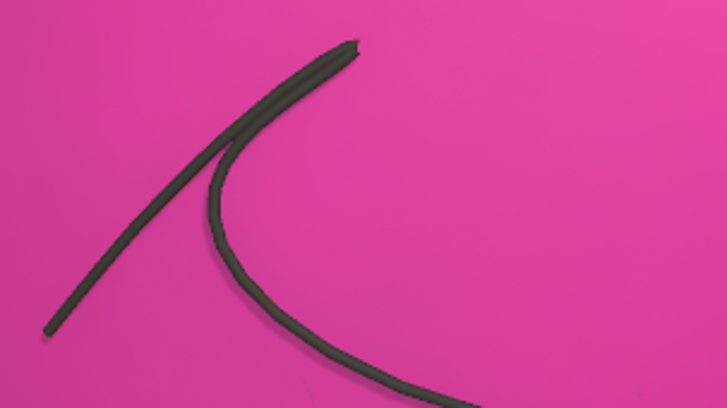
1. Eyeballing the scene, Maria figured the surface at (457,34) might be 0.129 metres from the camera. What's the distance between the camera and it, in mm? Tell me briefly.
Somewhere near 170 millimetres.
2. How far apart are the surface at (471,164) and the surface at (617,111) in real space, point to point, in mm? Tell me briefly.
roughly 47 millimetres
